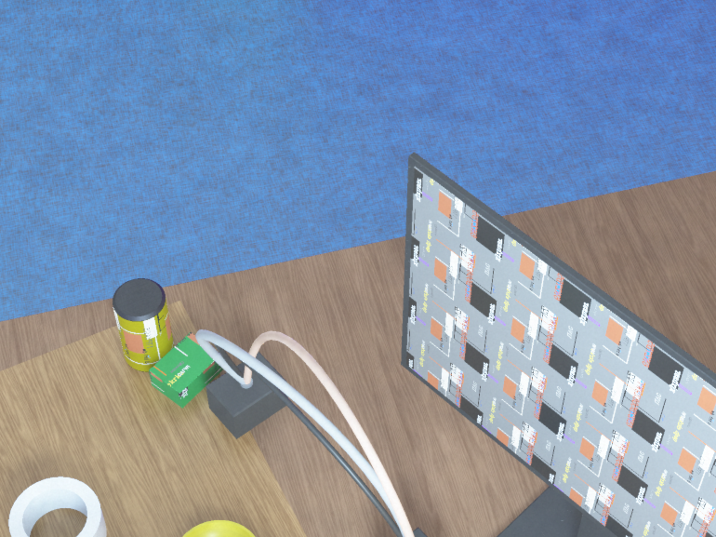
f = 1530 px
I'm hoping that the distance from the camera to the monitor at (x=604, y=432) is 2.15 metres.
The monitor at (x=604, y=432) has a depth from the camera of 1.56 metres.
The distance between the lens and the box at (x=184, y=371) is 1.94 metres.
